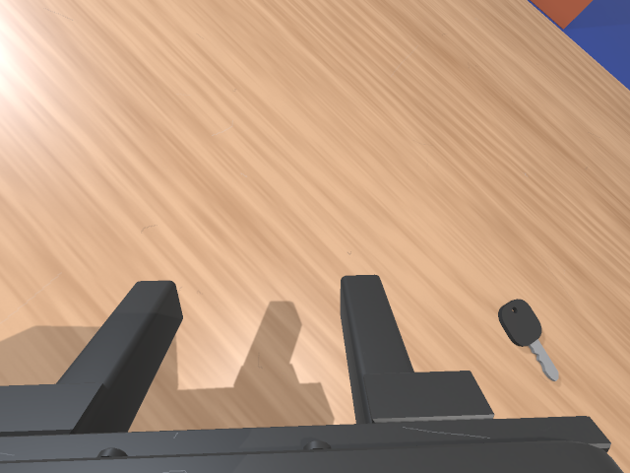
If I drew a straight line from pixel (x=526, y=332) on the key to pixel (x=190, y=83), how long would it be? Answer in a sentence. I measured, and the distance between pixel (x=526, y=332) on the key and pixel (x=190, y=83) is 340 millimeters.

Measured in 3D, the distance from pixel (x=526, y=332) on the key to pixel (x=190, y=83) is 340 millimeters.

